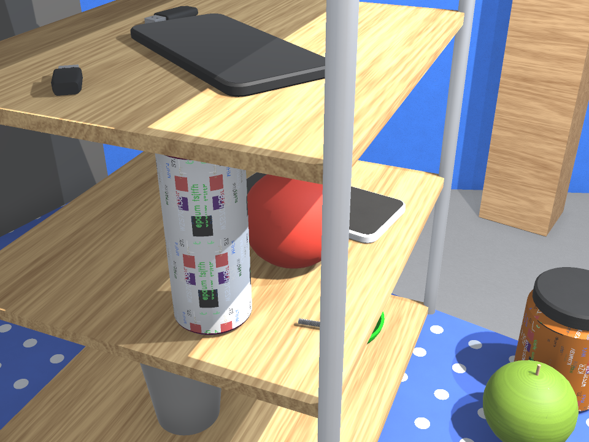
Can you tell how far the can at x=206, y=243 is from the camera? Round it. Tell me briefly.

Maybe 40 centimeters.

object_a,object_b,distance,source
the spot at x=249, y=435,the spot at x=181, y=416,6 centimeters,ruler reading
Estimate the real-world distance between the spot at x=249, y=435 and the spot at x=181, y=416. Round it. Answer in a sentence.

I get 6 centimeters.

